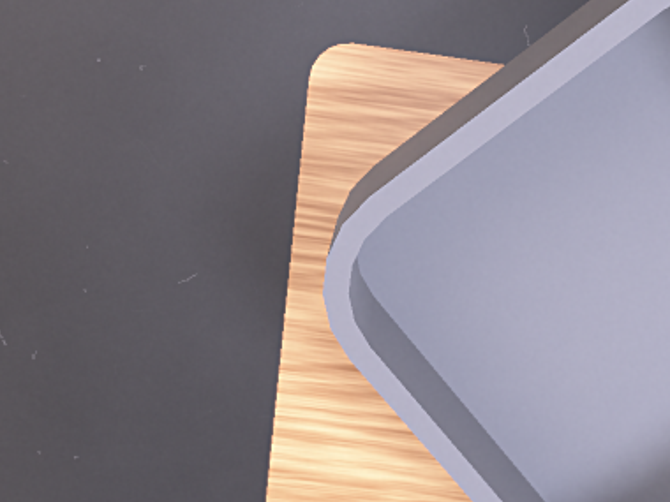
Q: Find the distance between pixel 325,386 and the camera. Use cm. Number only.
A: 28.9
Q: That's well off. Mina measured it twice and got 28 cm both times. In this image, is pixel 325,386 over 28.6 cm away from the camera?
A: No
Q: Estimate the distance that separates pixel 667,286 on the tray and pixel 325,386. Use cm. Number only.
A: 13.1
